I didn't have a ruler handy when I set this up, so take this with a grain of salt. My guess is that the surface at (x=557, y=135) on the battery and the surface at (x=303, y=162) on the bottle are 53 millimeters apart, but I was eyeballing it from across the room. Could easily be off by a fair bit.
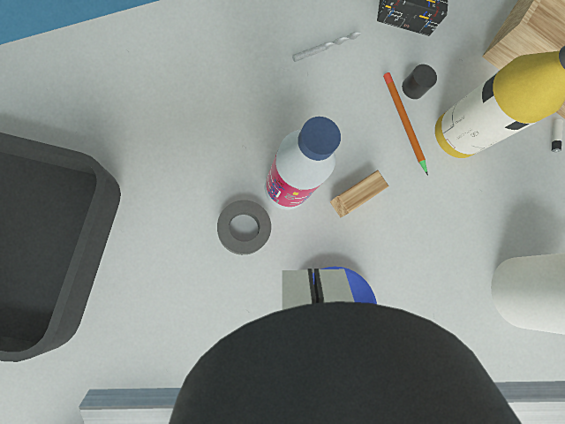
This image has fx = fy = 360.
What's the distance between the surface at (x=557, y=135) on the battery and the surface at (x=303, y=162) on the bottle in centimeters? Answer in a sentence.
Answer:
The distance from the surface at (x=557, y=135) on the battery to the surface at (x=303, y=162) on the bottle is 40 centimetres.
